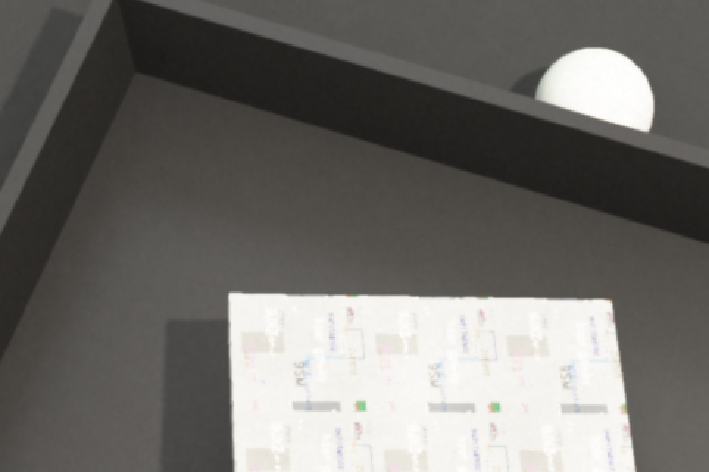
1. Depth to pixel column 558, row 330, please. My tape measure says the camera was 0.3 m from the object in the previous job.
1.051 m
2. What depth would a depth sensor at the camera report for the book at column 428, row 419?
1.016 m
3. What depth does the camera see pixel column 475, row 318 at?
1.049 m
